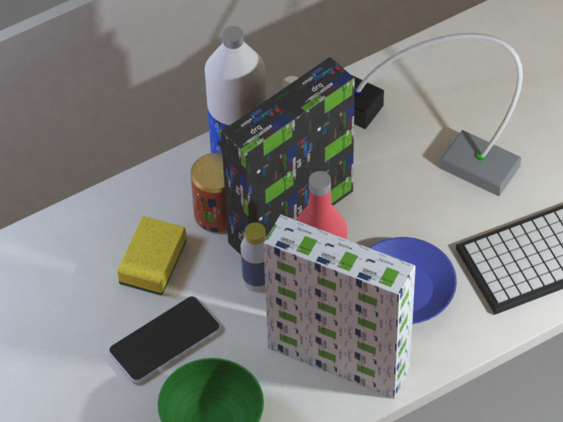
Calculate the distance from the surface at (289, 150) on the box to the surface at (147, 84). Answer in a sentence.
From the surface at (289, 150) on the box to the surface at (147, 84) it is 0.6 m.

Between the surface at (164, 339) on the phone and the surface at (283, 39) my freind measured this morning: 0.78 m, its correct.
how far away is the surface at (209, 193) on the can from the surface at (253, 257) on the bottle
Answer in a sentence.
The straight-line distance between the surface at (253, 257) on the bottle and the surface at (209, 193) on the can is 0.12 m.

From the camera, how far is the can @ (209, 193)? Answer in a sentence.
The distance between the lens and the can @ (209, 193) is 3.18 m.

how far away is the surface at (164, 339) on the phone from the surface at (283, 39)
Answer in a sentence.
Between the surface at (164, 339) on the phone and the surface at (283, 39), the distance is 0.78 m.

